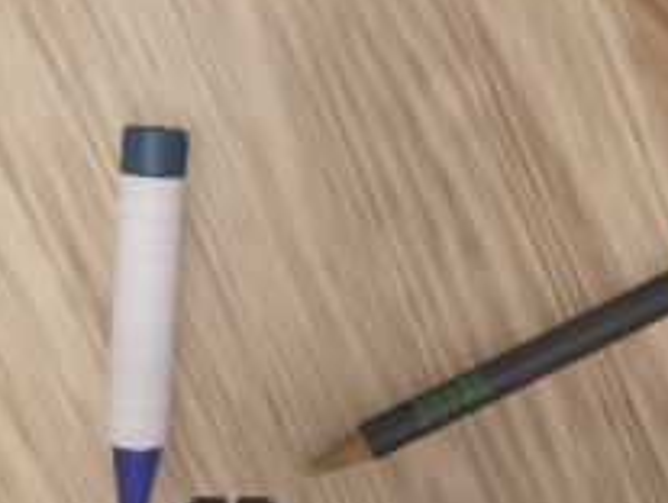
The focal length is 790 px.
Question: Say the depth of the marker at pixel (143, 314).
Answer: 18.3 cm

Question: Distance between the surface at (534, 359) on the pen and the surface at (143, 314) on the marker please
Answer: 9.6 cm

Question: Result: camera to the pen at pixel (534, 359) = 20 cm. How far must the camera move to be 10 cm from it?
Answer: 10 cm

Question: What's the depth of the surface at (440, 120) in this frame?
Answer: 19.6 cm

